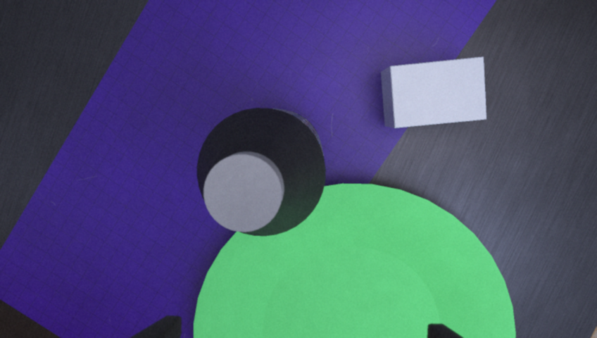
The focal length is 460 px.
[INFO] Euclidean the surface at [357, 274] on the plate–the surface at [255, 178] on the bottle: 232 millimetres
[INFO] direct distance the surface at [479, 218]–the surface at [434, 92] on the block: 122 millimetres
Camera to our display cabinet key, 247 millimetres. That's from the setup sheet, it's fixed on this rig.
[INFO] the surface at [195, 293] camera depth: 392 millimetres
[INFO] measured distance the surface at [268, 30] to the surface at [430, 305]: 259 millimetres
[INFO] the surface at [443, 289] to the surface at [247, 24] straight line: 264 millimetres
